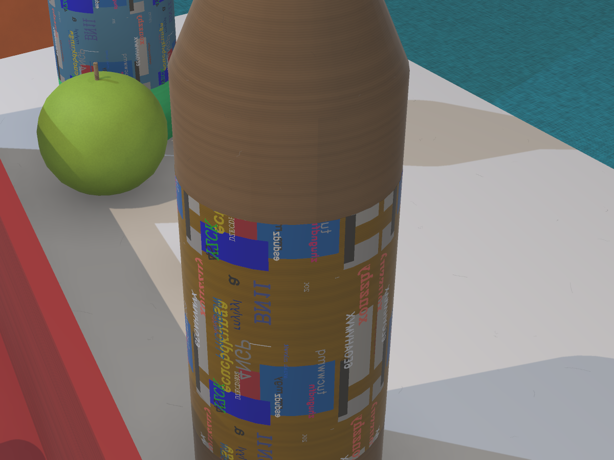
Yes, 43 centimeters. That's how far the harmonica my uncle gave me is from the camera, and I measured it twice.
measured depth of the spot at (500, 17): 320 centimeters
